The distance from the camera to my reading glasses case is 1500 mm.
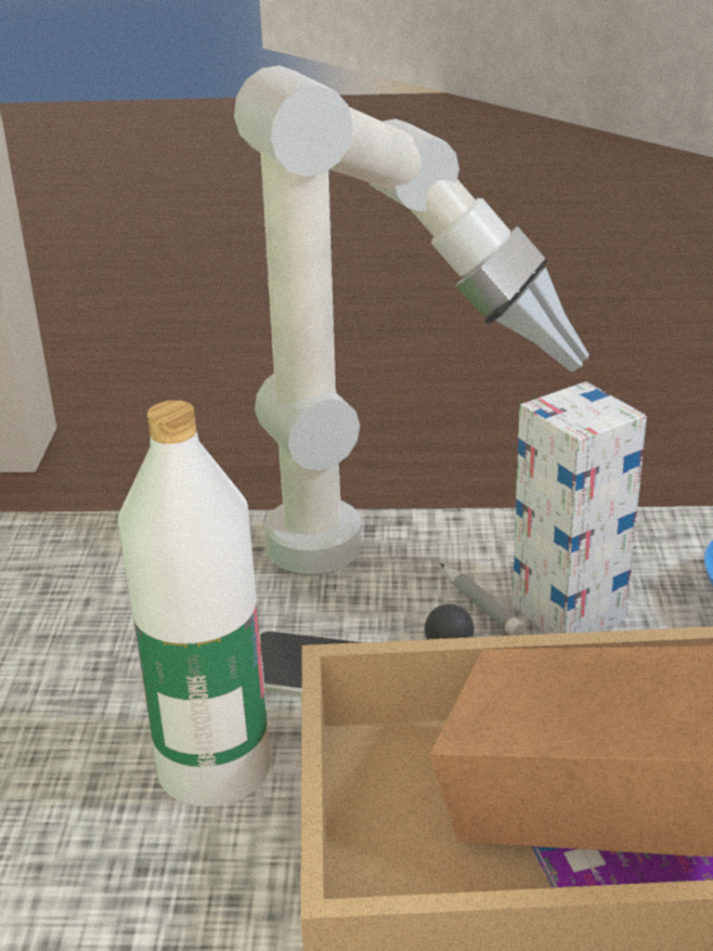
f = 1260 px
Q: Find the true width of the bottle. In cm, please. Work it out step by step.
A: Depth ~ 87.8 cm
Edge pixels: (132, 612), (256, 594)
Size in the image = sqrt((256 - 132)**2 + (612 - 594)**2) = 125 px
Actual size = depth * size in the image / focal length = 87.8 * 125 / 1260 = 8.7 cm
